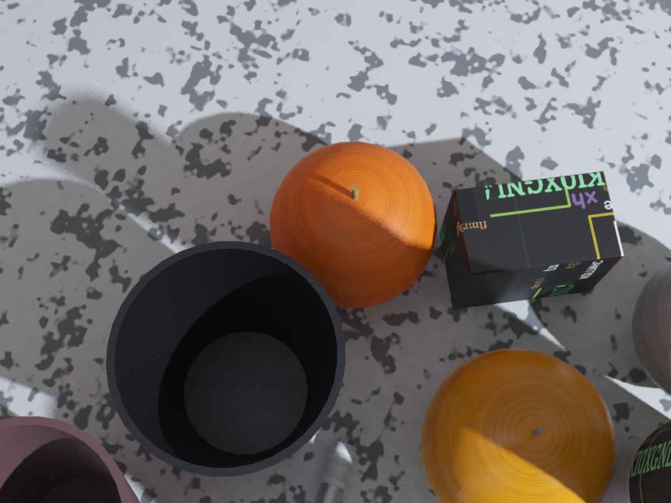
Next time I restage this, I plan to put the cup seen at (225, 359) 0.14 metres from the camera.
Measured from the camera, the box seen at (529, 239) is 0.39 metres away.
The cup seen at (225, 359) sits 0.42 metres from the camera.
